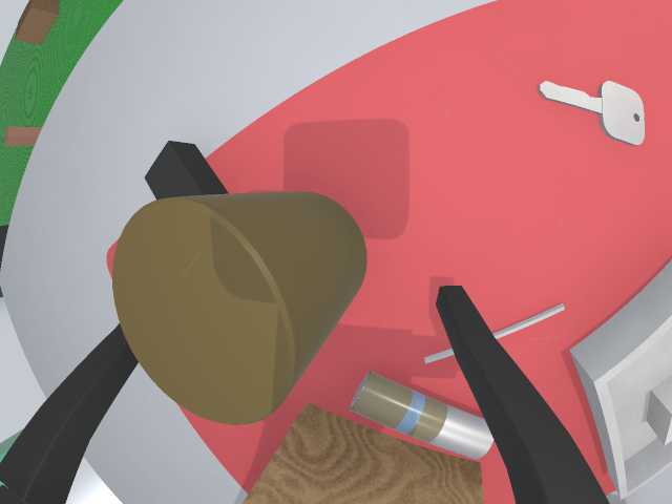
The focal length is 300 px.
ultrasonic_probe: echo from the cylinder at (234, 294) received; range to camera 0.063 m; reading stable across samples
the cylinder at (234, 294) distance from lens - 0.063 m.
